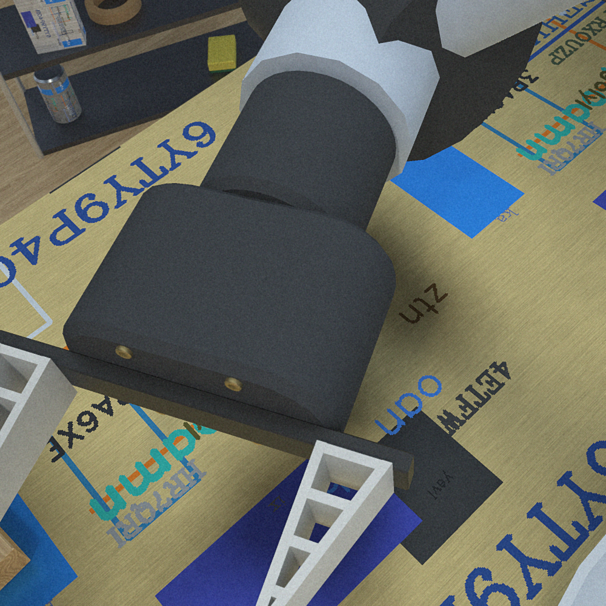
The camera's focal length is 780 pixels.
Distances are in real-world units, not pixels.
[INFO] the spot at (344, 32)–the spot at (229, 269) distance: 9.7 cm
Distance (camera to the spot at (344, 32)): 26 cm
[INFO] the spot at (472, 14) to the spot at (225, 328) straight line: 14 cm
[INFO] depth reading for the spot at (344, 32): 26 cm
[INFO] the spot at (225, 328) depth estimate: 21.1 cm
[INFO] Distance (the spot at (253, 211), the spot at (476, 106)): 13.2 cm
